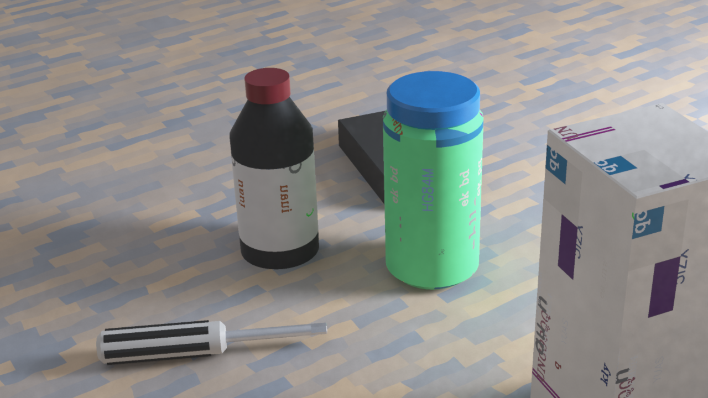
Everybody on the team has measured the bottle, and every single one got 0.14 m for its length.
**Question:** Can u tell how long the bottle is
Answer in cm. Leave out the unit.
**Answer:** 14

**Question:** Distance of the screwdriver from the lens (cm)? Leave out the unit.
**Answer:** 68.3

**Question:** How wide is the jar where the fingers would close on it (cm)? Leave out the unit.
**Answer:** 6.3

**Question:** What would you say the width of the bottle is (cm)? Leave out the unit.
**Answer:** 5.5

